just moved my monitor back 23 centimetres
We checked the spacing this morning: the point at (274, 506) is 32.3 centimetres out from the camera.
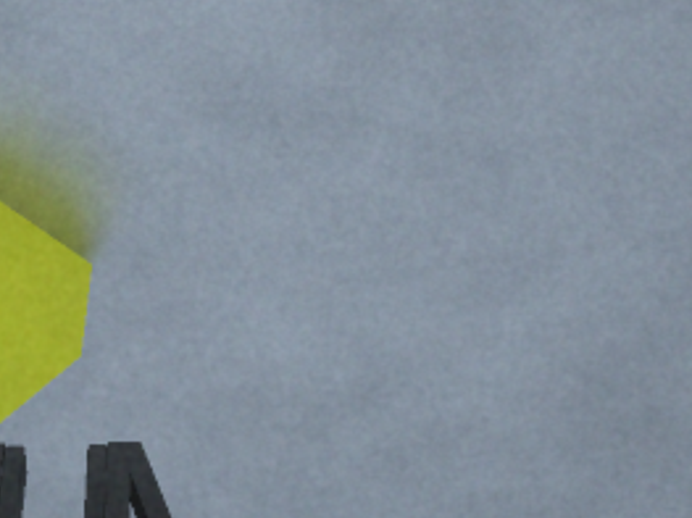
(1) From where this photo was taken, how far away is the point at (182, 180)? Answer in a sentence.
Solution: That's 25.1 centimetres.
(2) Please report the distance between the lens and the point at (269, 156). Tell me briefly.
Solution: Depth: 24.9 centimetres.
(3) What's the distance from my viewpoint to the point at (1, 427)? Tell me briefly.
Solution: 29.5 centimetres from the camera.
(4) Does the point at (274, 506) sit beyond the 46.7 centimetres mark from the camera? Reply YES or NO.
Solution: NO
